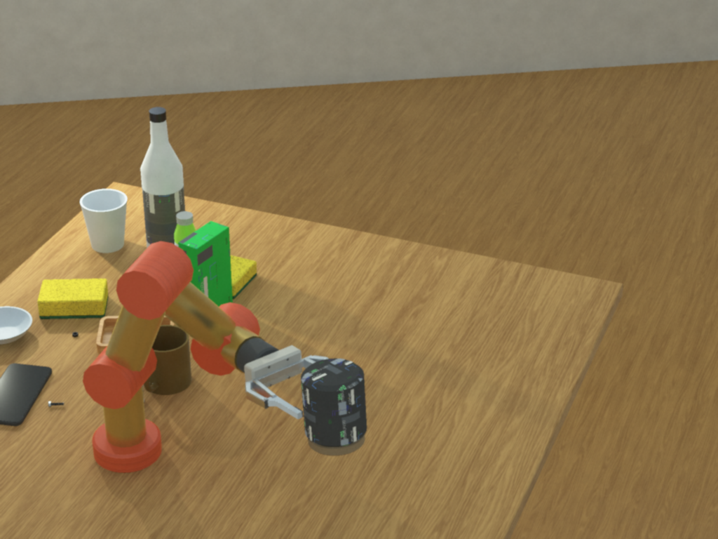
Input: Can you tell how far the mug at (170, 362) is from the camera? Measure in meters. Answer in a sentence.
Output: Seen from the camera, the mug at (170, 362) lies at a depth of 2.51 meters.
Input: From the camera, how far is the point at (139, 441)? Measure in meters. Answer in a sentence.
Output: Measured from the camera, the point at (139, 441) is 2.38 meters away.
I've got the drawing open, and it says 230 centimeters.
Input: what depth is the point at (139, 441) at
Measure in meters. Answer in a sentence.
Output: Relative to the camera, the point at (139, 441) sits at a depth of 2.3 meters.
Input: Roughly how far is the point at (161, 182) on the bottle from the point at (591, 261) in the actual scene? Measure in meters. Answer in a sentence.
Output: The distance from the point at (161, 182) on the bottle to the point at (591, 261) is 1.94 meters.
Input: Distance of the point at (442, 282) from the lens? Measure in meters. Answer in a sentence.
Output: The range from the camera to the point at (442, 282) is 2.75 meters.
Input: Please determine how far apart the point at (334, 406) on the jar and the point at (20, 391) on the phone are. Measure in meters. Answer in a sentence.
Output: The Euclidean distance from the point at (334, 406) on the jar to the point at (20, 391) on the phone measures 0.62 meters.
